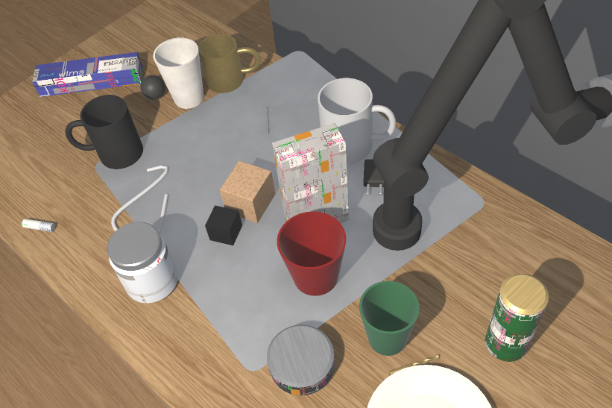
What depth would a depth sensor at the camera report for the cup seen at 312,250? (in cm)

95.5

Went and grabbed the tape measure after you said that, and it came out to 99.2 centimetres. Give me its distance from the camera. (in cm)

99.2

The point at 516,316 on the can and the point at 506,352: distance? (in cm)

9.5

